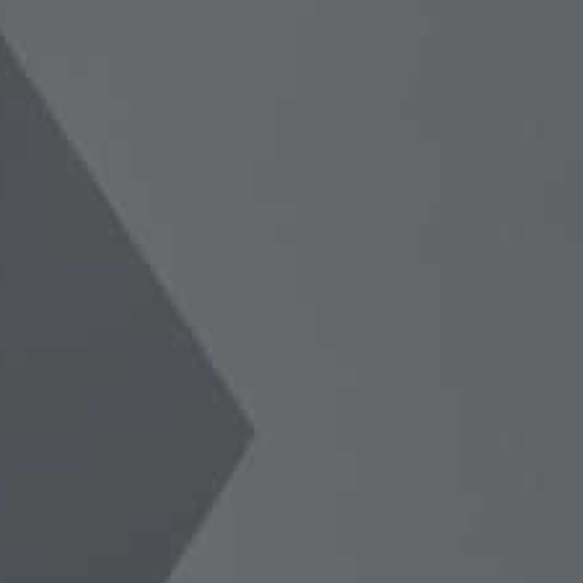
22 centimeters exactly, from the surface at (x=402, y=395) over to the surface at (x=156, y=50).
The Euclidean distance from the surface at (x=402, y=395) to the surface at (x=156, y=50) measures 22 centimeters.
